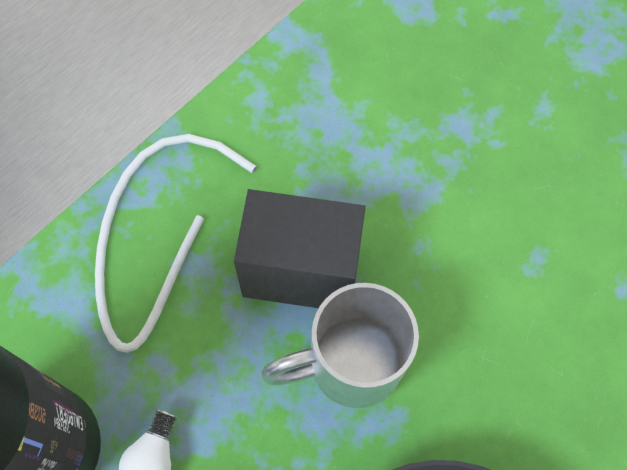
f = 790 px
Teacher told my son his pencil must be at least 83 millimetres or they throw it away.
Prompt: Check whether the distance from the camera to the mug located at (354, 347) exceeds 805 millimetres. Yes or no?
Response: no

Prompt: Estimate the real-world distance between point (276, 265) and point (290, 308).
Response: 84 millimetres

